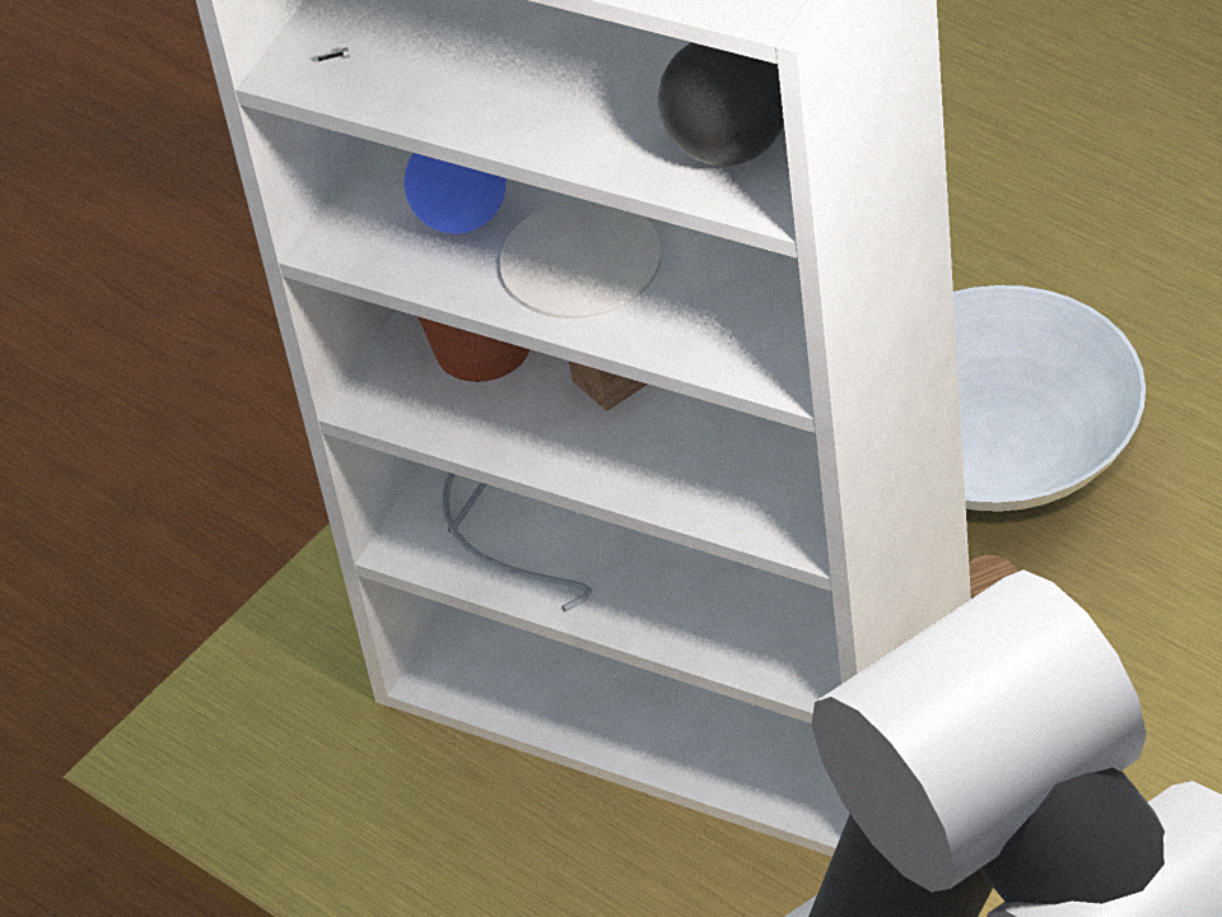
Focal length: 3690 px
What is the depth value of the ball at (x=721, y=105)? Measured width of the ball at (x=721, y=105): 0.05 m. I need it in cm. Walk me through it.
Real size = 5.0 cm (as stated)
Edge pixels: (658, 92), (783, 124)
Size in pixels = √((783 − 658)² + (124 − 92)²) = 129 px
Depth = focal length × real size / size in pixels = 3690 × 5.0 / 129 = 143.0 cm
